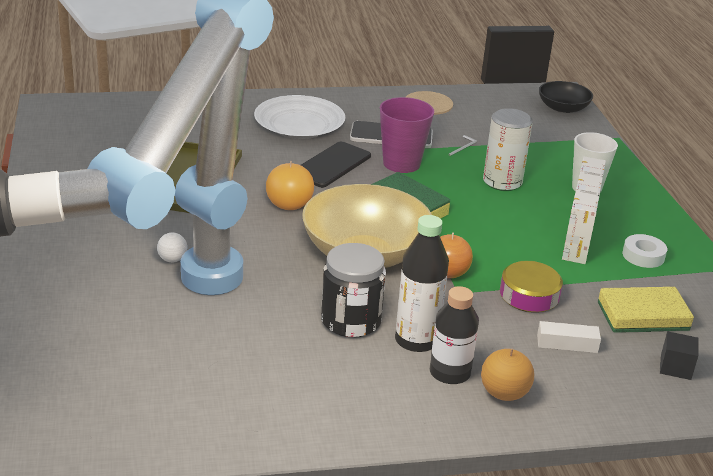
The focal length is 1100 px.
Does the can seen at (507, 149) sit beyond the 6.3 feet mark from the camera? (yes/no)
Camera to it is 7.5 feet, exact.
yes

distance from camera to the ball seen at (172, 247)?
6.6 feet

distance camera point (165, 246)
6.6 feet

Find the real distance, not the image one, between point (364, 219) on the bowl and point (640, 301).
1.8 feet

